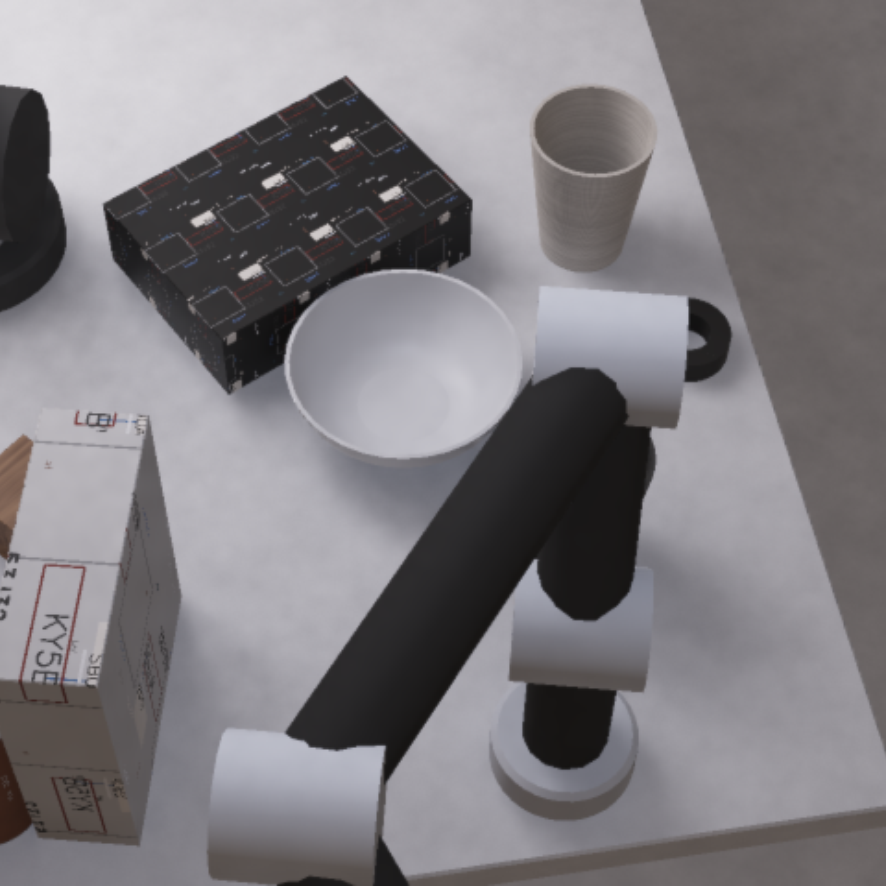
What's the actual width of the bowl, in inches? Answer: 6.2 inches.
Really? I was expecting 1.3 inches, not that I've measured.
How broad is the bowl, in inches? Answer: 6.2 inches.
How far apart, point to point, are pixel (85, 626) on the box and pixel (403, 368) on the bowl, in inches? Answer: 16.1 inches.
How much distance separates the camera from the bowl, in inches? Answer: 54.7 inches.
